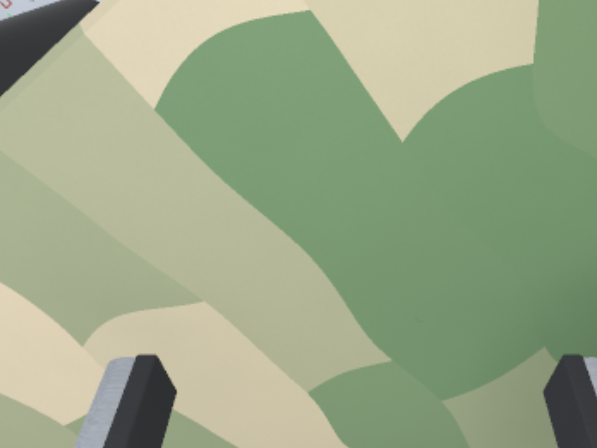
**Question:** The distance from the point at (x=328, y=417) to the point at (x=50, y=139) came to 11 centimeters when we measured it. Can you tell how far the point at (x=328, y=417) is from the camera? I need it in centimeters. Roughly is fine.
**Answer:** Depth: 16 centimeters.

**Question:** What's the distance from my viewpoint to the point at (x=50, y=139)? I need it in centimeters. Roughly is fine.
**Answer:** The depth is 11 centimeters.

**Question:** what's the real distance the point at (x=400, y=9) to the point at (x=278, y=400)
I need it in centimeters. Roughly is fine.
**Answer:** 12 centimeters

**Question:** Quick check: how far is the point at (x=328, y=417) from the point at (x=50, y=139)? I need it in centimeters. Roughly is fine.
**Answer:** It's 11 centimeters, as stated.

